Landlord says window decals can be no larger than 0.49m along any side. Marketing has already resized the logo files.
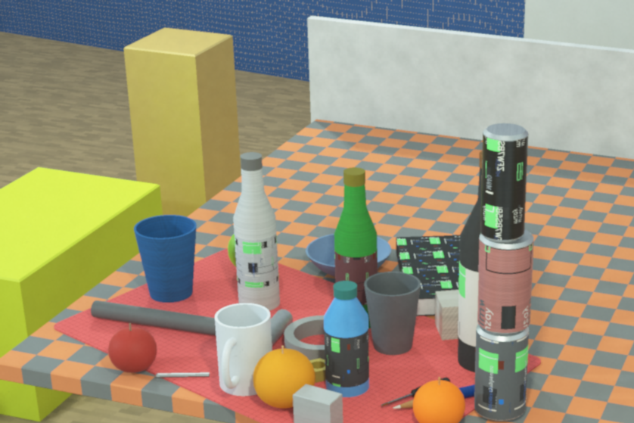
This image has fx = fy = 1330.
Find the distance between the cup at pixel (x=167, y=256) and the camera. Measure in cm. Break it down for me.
Real size ~ 13.2 cm
Opposite edges: (165, 215), (165, 302)
Size in pixels = 302 - 215 = 87 px
Depth = focal length * real size / size in pixels = 1330 * 13.2 / 87 = 201.8 cm
